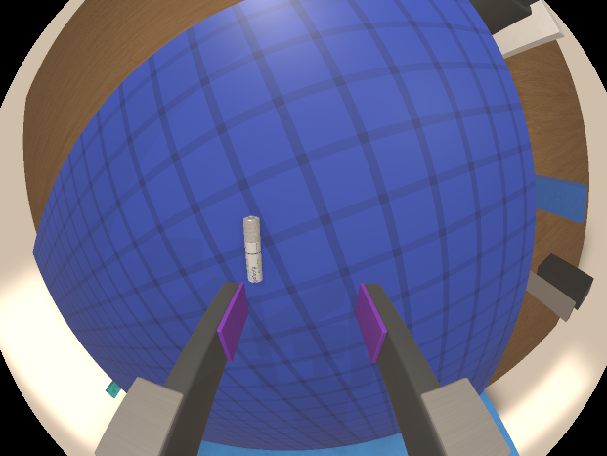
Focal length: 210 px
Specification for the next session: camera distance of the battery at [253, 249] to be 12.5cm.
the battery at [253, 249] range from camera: 12.7cm.
